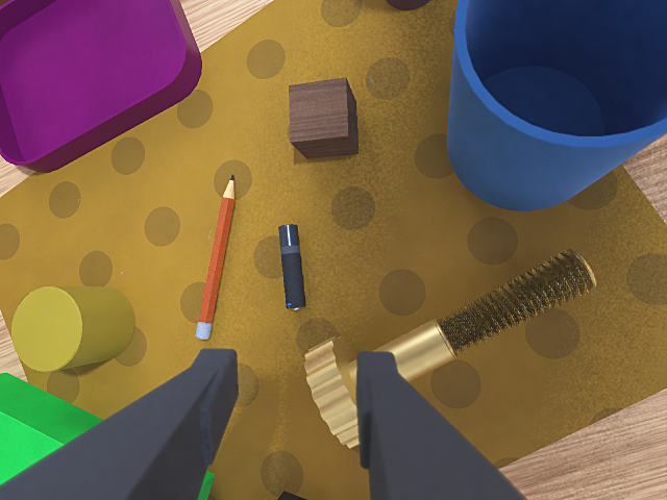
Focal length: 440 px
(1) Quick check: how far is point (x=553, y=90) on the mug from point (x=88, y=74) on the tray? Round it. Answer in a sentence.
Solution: The vector from point (x=553, y=90) on the mug to point (x=88, y=74) on the tray has a length of 0.27 m.
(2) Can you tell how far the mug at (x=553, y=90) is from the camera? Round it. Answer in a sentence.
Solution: Along the camera's viewing axis, the mug at (x=553, y=90) is 0.21 m out.
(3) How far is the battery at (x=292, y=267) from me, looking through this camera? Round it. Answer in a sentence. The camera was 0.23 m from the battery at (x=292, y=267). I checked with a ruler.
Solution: The battery at (x=292, y=267) sits 0.23 m from the camera.
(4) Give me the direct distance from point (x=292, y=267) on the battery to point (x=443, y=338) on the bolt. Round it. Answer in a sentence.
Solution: As the crow flies, point (x=292, y=267) on the battery to point (x=443, y=338) on the bolt is 0.09 m.
